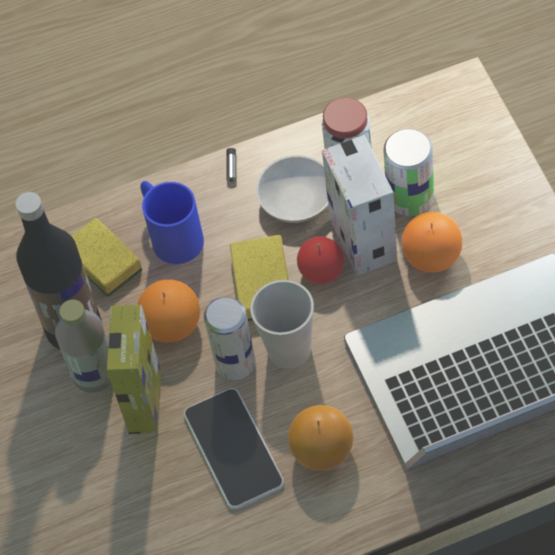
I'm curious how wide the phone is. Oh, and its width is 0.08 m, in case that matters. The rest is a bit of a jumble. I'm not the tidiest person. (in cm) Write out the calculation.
True span = 8.0 cm (given)
Answer: 8.0 cm
